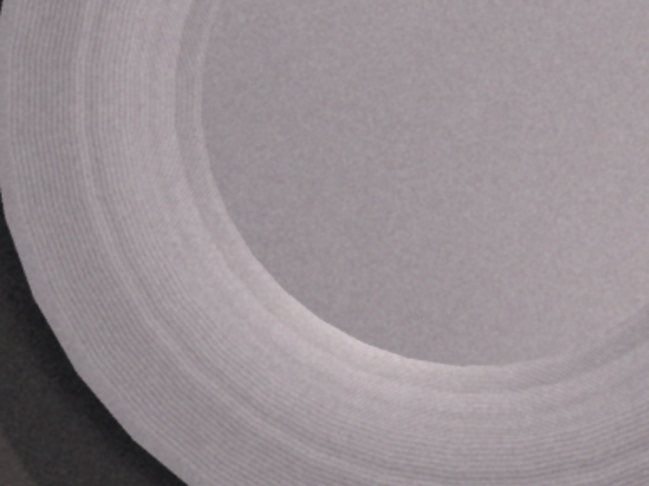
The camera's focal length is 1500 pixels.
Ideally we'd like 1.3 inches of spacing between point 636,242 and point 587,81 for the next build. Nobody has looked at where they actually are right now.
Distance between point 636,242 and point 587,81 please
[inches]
About 1.4 inches

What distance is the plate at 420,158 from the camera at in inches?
About 12.4 inches

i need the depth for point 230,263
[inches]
About 12.1 inches

